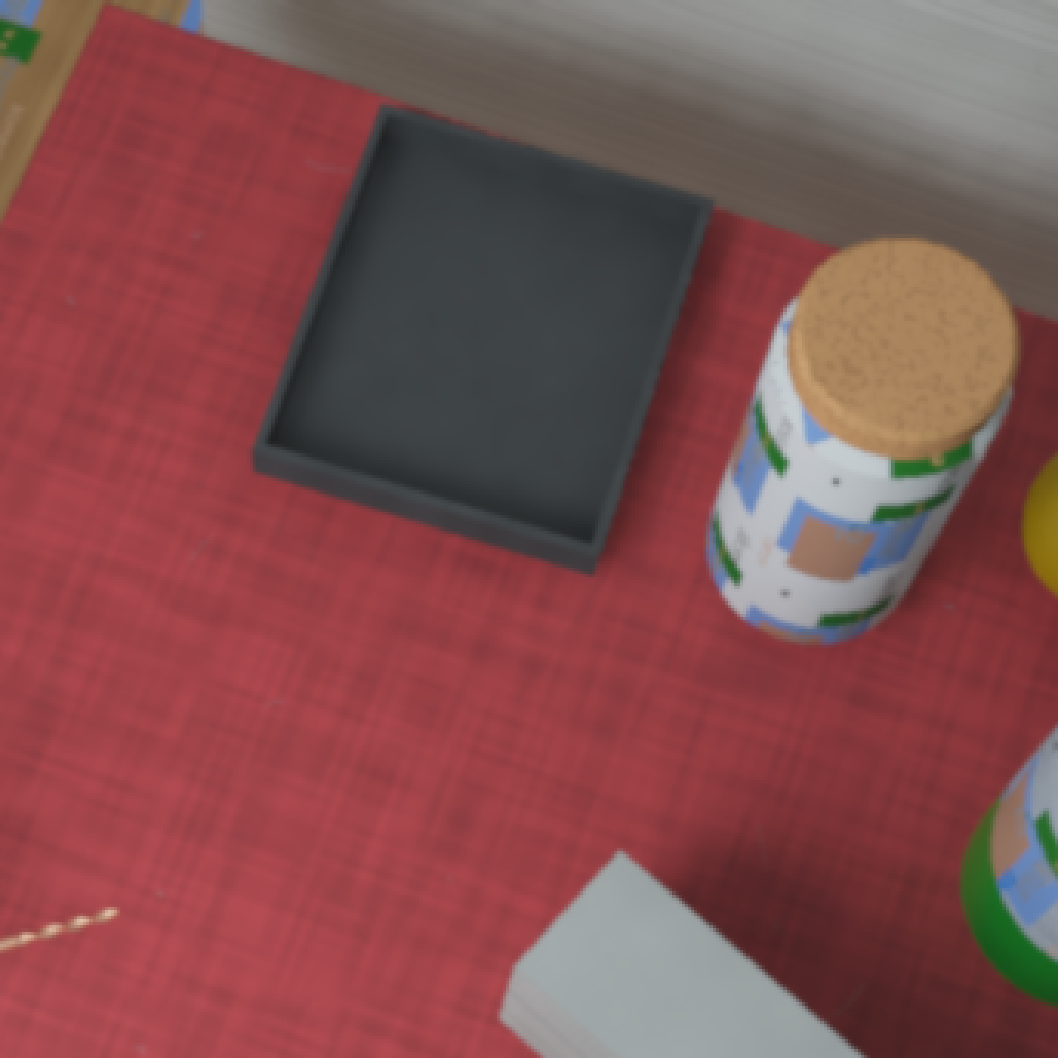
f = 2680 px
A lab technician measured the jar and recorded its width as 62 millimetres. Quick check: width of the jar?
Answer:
62 millimetres
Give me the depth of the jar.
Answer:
approximately 706 millimetres
